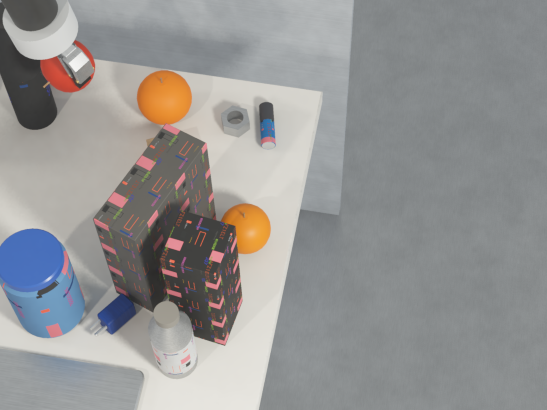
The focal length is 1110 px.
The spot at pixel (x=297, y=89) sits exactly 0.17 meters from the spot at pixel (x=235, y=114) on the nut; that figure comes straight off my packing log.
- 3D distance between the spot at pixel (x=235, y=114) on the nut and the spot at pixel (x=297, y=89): 0.17 meters
